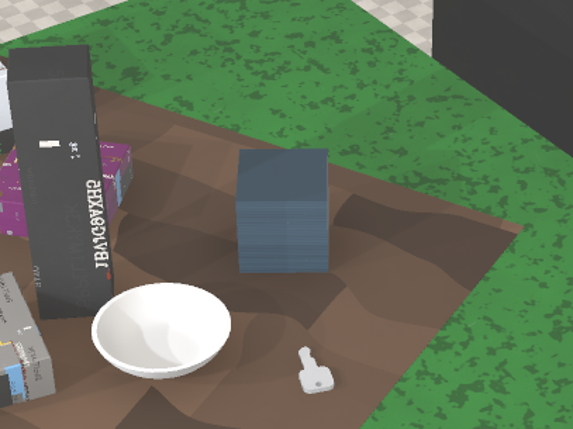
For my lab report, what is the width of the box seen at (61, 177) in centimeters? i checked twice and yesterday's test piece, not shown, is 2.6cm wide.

4.5cm

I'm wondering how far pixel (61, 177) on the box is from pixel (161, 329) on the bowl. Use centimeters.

11.3cm

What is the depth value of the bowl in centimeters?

112.1cm

